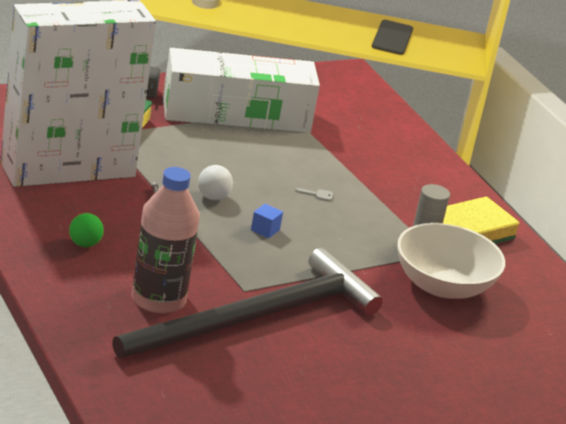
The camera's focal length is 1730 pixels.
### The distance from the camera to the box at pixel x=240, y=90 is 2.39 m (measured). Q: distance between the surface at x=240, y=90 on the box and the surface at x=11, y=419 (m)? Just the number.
0.93

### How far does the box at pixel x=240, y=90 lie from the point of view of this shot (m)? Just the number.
2.39

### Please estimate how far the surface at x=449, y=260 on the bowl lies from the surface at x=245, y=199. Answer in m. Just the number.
0.28

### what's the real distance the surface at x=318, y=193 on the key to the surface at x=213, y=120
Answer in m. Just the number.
0.22

